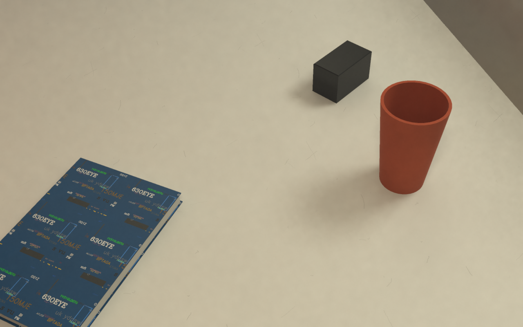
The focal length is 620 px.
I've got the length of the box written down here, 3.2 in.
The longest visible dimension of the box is 3.2 in.
